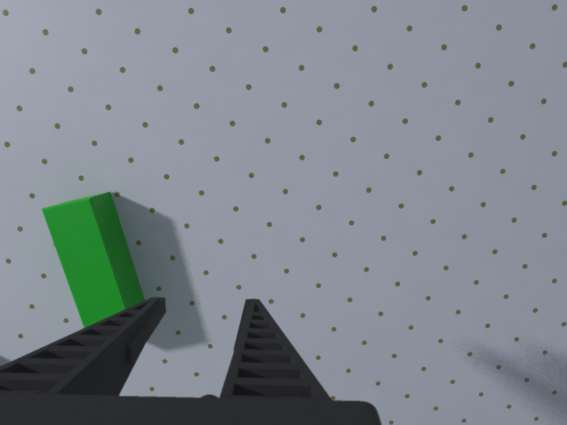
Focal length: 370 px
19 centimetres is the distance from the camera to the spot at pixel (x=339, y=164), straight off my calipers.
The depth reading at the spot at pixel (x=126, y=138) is 18.6 centimetres.
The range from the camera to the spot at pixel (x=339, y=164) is 19 centimetres.
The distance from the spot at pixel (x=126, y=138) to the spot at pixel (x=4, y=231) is 8.2 centimetres.
